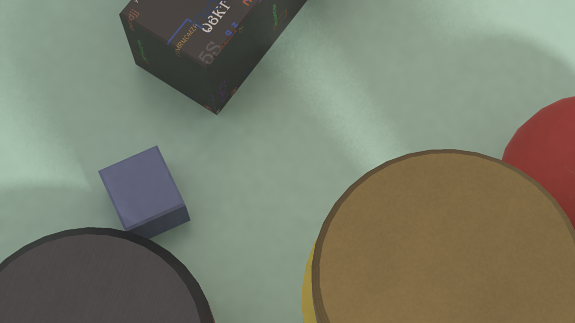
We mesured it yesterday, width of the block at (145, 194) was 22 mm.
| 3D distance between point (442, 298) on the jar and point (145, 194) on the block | 171 mm. |
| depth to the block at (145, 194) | 436 mm. |
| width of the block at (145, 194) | 22 mm. |
